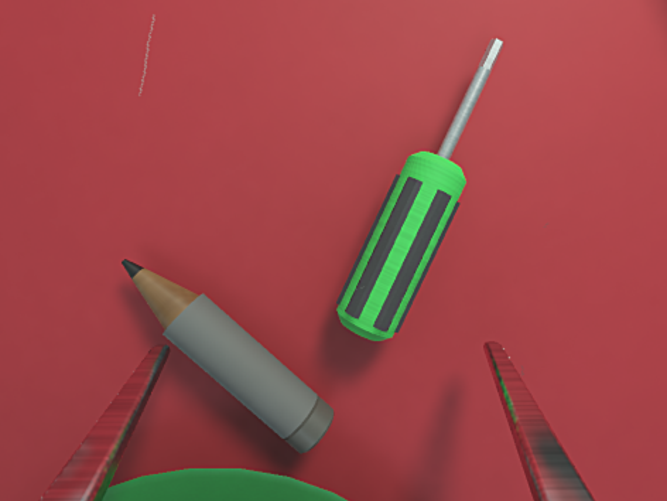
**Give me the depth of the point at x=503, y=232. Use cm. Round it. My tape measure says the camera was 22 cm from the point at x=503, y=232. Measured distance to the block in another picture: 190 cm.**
22 cm

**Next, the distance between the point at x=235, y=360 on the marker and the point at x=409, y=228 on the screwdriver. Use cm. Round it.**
10 cm

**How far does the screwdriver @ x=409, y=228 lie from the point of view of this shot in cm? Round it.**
19 cm

